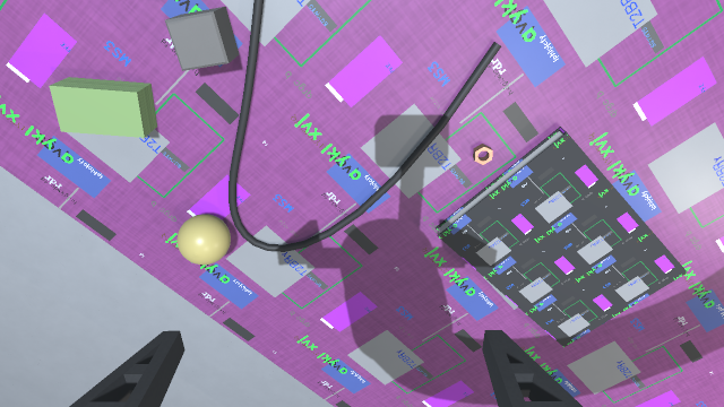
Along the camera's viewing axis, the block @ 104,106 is 0.304 m out.
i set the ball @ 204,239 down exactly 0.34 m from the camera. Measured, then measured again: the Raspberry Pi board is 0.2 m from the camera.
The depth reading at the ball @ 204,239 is 0.34 m.
